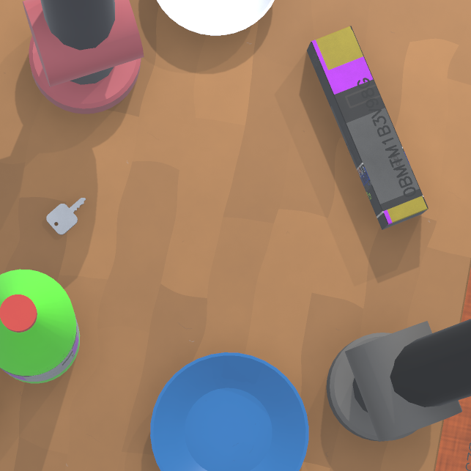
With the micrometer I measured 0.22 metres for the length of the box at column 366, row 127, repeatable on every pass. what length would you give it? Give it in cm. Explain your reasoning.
True span: about 22.0 cm (as stated)
There's nothing to calculate: the length is 22.0 cm.
